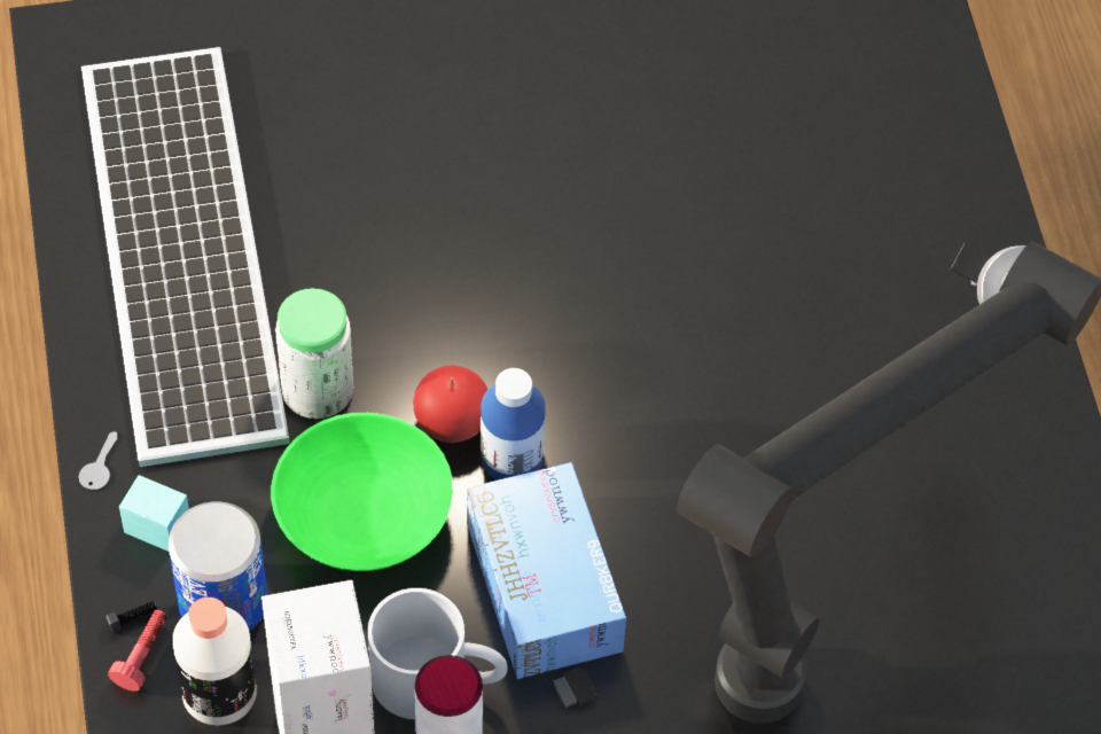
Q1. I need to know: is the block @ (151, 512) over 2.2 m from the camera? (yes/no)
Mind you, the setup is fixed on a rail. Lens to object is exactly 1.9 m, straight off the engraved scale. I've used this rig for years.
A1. no

